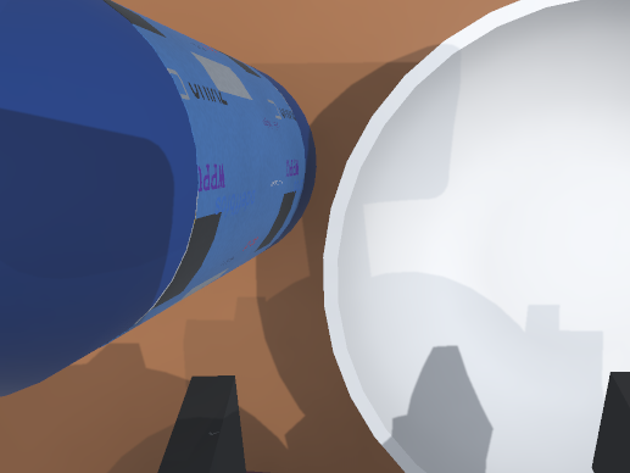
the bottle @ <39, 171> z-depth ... 60 mm
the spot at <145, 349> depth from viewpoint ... 181 mm
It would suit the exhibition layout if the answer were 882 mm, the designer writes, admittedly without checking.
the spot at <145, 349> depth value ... 181 mm
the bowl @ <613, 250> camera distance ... 152 mm
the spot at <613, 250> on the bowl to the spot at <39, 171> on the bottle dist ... 132 mm
